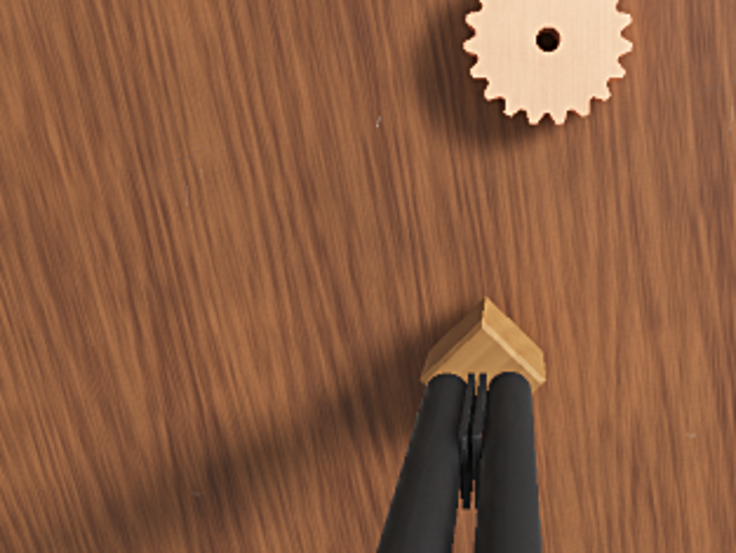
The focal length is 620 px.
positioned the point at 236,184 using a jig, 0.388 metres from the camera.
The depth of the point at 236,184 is 0.388 metres.
